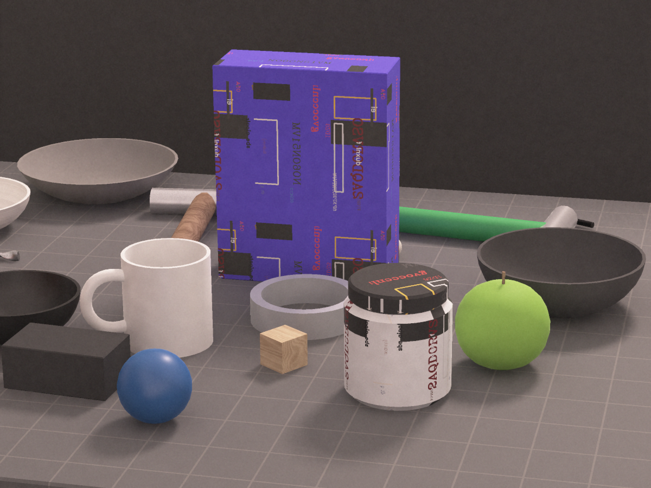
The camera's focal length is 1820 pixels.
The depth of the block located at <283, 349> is 1.46 m.
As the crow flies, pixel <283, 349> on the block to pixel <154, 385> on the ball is 0.15 m.
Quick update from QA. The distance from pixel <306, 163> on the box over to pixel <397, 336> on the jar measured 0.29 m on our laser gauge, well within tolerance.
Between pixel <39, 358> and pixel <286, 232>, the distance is 0.3 m.
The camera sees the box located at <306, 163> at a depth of 1.61 m.
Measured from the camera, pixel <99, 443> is 1.34 m away.
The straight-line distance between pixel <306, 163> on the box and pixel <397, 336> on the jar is 0.29 m.
